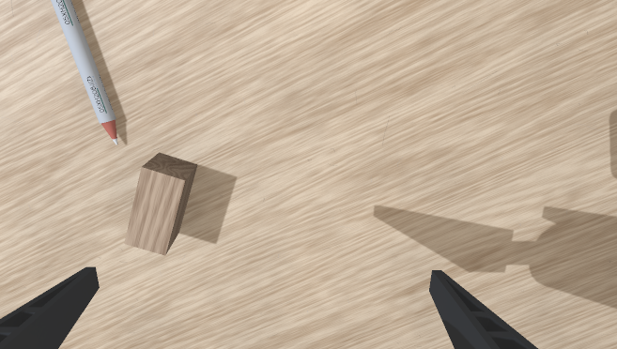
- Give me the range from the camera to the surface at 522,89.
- about 26.8 cm
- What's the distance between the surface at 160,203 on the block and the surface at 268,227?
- about 7.9 cm
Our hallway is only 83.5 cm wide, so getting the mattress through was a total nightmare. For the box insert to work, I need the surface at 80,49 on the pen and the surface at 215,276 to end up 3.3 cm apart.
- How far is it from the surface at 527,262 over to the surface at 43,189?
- about 35 cm
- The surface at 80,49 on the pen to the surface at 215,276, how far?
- about 17.4 cm
